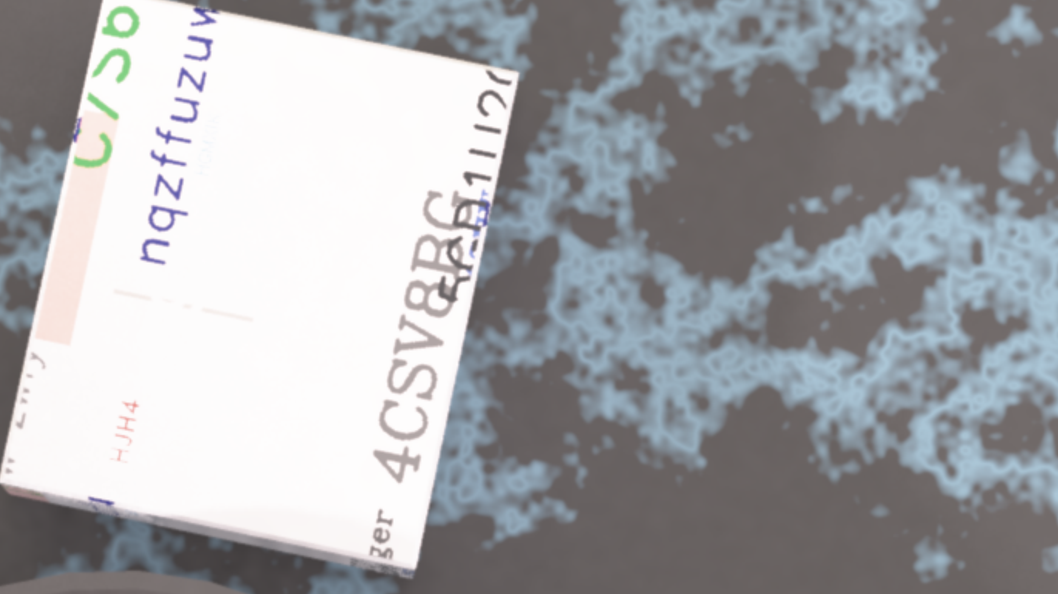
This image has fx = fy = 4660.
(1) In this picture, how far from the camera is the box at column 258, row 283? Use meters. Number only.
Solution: 0.801
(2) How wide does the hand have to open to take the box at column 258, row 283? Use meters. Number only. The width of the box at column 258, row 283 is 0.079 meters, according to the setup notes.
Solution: 0.079
